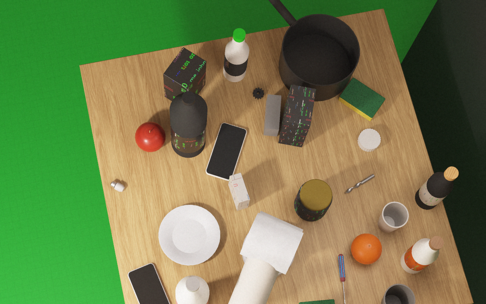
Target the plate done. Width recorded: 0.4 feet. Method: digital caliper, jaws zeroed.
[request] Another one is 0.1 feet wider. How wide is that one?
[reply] 0.5 feet
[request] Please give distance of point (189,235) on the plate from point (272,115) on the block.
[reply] 1 foot
